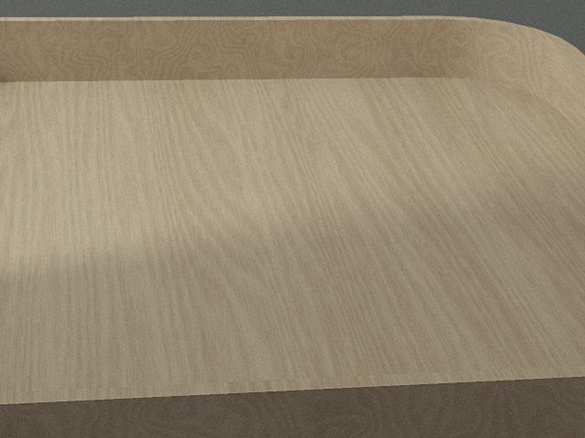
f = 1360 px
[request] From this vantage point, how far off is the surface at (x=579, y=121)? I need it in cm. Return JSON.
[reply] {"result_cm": 53.7}
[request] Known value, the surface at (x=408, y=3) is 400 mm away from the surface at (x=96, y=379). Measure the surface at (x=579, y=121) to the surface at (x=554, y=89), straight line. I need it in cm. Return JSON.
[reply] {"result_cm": 3}
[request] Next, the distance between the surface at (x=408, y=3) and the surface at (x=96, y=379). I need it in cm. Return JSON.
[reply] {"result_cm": 40}
